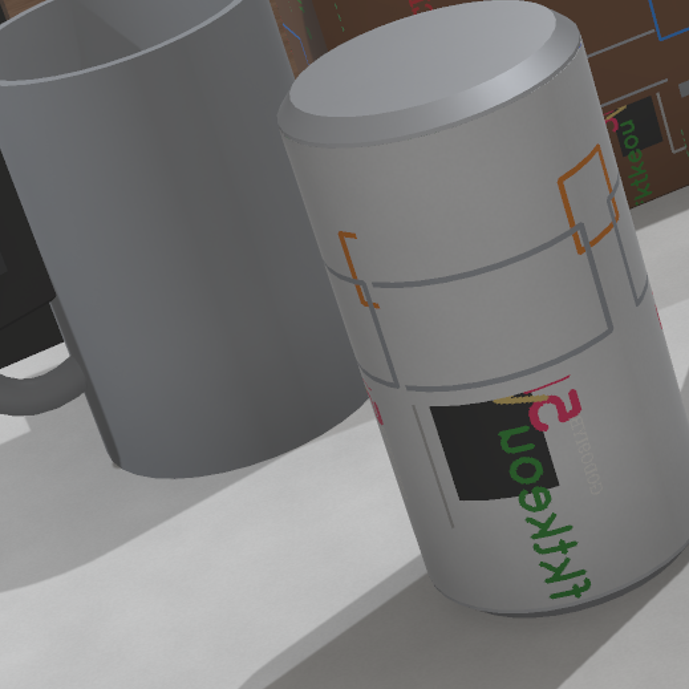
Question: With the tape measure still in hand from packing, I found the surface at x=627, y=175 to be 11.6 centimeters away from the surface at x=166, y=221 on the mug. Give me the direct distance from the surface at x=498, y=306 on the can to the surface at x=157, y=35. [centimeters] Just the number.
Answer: 15.1

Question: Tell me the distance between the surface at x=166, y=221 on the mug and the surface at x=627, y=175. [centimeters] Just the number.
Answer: 11.6

